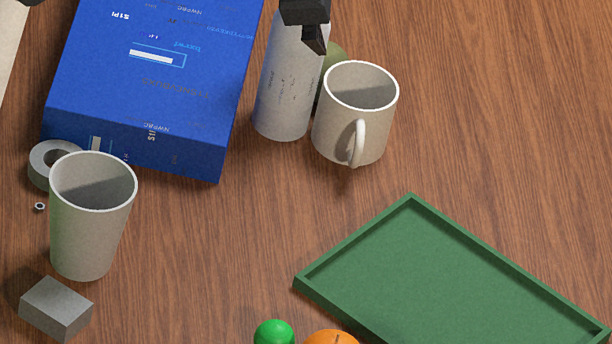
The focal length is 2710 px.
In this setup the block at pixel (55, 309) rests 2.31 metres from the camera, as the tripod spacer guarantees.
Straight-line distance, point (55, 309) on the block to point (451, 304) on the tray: 0.36 metres.
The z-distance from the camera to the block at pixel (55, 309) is 2.31 metres.
